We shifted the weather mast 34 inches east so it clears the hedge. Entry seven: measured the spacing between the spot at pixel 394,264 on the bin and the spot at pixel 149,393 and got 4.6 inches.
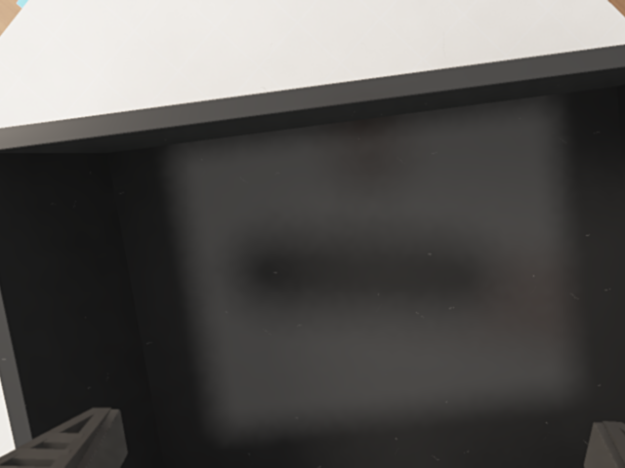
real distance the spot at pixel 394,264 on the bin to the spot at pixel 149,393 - 4.6 inches
